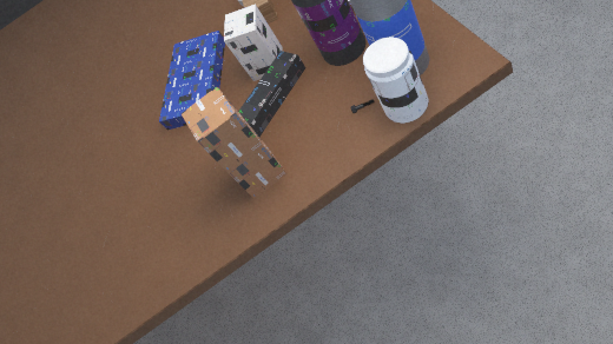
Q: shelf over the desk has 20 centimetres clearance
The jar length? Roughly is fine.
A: 14 centimetres
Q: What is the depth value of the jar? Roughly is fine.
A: 82 centimetres
